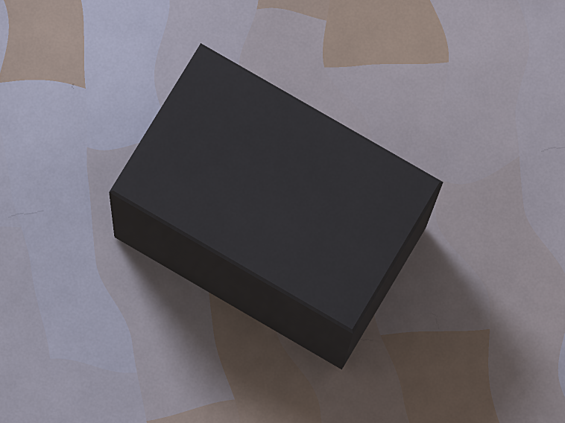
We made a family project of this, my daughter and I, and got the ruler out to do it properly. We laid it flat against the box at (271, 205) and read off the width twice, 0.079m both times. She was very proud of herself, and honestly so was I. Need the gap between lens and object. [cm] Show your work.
True size = 7.9 cm (from the question)
Edges: (146, 132), (395, 277)
Size in the image = sqrt((395 - 146)^2 + (277 - 132)^2) = 288 px
Focal length: about 2910 px
Distance = focal length * true size / size in the image = 2910 * 7.9 / 288 = 79.8 cm
